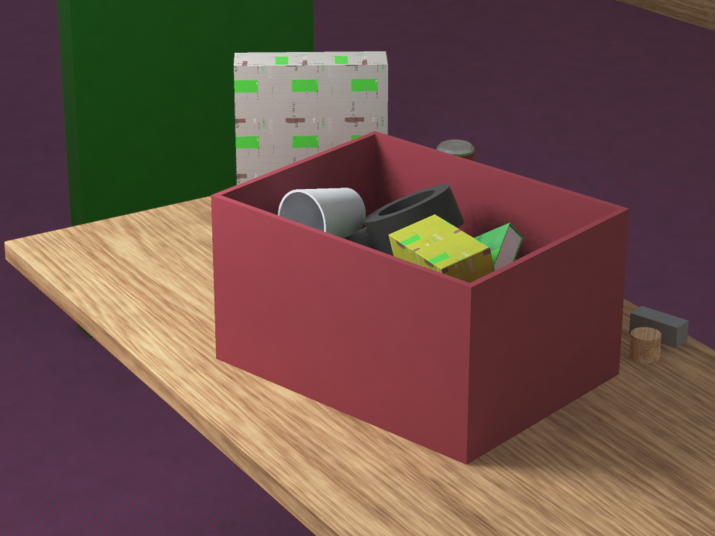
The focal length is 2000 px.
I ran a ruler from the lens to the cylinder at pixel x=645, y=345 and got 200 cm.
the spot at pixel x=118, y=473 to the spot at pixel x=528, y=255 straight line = 140 cm
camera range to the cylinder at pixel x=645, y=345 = 200 cm
